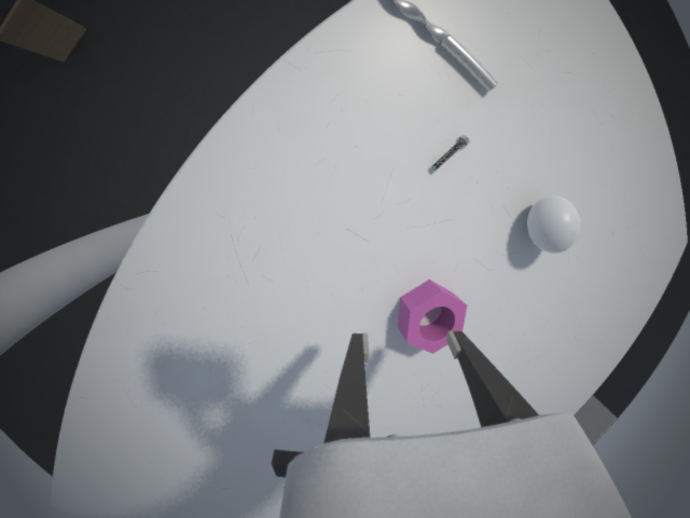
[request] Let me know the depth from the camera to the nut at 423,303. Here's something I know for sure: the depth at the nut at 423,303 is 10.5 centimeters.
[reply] It's 10.5 centimeters away.
